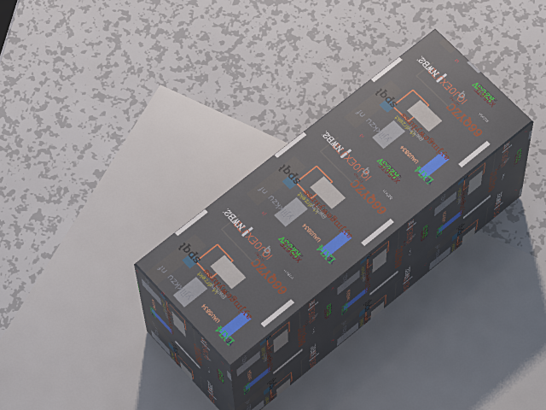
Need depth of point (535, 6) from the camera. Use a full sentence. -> Relative to the camera, point (535, 6) sits at a depth of 1196 mm.
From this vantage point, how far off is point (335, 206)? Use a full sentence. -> Along the camera's viewing axis, point (335, 206) is 1054 mm out.
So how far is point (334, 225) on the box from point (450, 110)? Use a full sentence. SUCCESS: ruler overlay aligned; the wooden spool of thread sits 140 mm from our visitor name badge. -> Point (334, 225) on the box and point (450, 110) are 83 mm apart.
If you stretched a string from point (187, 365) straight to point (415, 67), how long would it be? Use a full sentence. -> Measured point to point, point (187, 365) and point (415, 67) are 183 mm apart.
